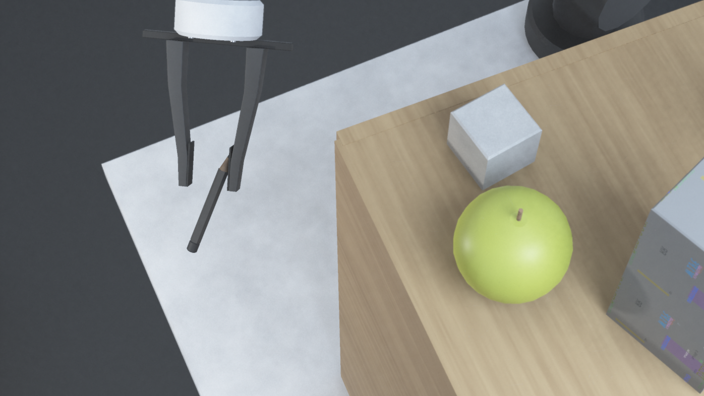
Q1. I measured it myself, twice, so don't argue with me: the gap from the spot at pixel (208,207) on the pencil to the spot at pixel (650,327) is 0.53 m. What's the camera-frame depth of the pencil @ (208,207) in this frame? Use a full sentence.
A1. The depth of the pencil @ (208,207) is 1.221 m.

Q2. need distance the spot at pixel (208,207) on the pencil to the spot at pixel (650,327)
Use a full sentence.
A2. The segment joining the spot at pixel (208,207) on the pencil and the spot at pixel (650,327) has a length of 0.53 m.

